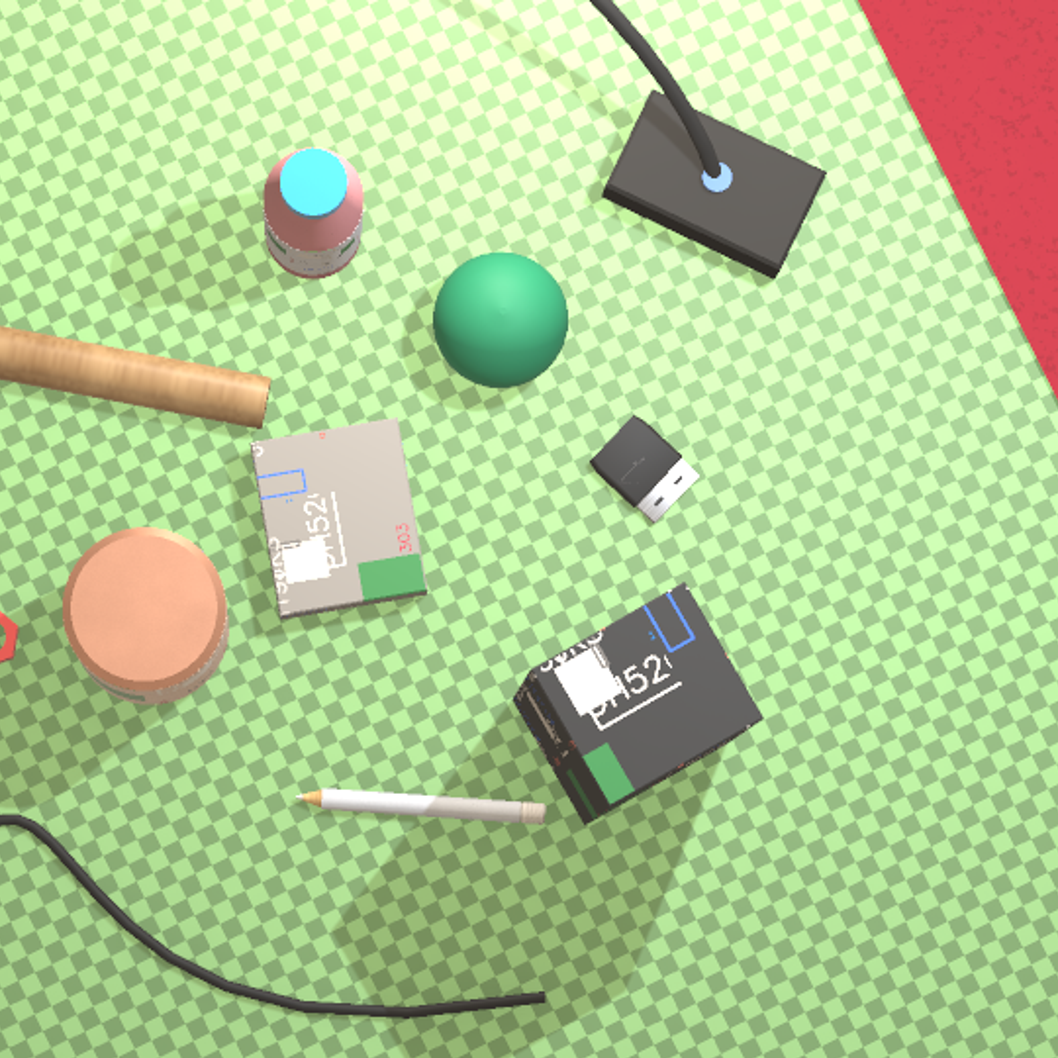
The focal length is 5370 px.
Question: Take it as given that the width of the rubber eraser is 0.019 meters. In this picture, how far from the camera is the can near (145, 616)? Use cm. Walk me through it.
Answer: Actual size ~ 7.3 cm
Opposite edges: (74, 652), (220, 579)
Size in the image = sqrt((220 - 74)**2 + (652 - 579)**2) = 163 px
Depth = focal length * actual size / size in the image = 5370 * 7.3 / 163 = 240.5 cm
